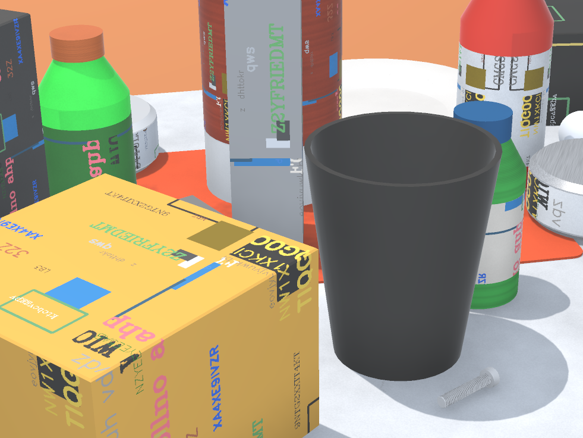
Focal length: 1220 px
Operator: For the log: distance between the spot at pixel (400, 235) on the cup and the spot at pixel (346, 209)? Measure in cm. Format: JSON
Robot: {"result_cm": 3}
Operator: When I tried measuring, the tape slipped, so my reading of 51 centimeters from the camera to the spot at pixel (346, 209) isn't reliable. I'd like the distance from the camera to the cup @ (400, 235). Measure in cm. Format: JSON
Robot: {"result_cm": 54}
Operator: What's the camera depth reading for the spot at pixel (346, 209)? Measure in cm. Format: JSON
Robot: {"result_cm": 54}
